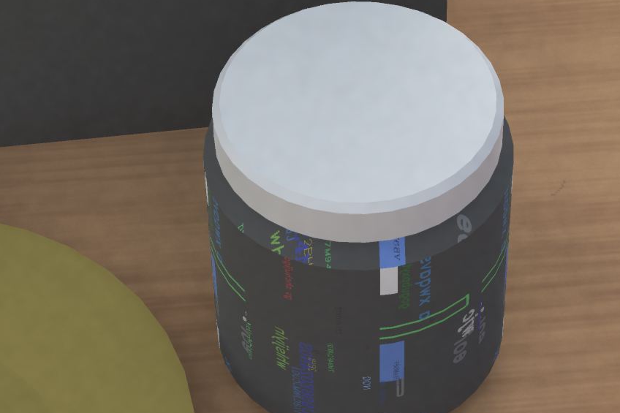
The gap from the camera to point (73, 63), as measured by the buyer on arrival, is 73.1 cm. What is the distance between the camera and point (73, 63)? 73.1 cm
